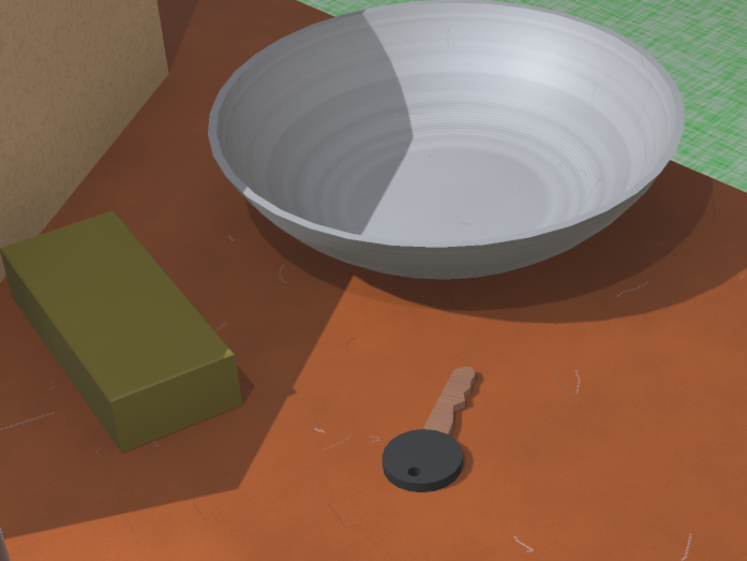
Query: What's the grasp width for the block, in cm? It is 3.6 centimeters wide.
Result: 3.6
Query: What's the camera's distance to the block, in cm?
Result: 41.2
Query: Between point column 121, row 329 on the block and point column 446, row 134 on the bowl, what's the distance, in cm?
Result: 13.9
